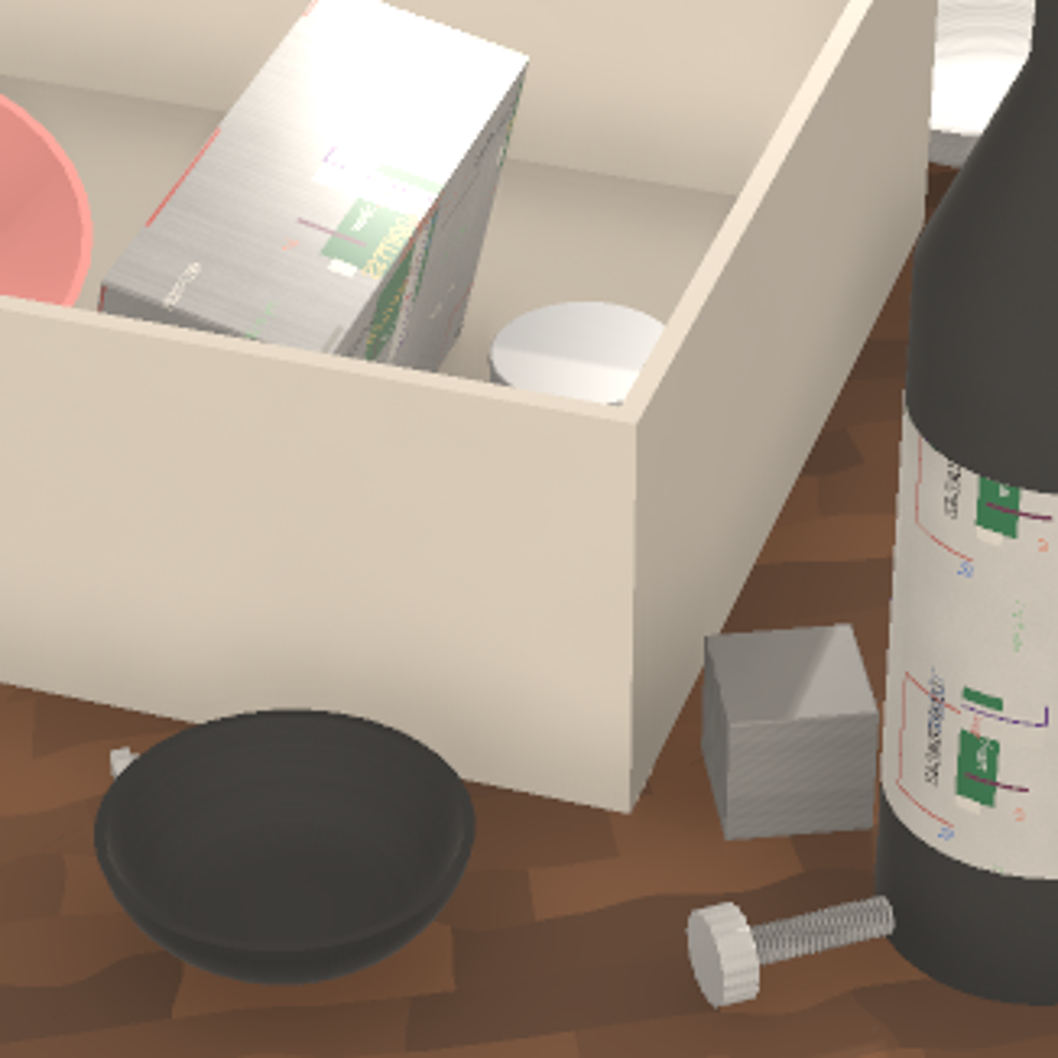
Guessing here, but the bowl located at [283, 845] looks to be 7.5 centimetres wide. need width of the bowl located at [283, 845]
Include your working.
Distance ≈ 108.6 cm
Opposite edges: (95, 848), (468, 848)
Apparent span = 468 - 95 = 373 px
Focal length ≈ 4430 px
Real span = distance * apparent span / focal length = 108.6 * 373 / 4430 = 9.1 cm
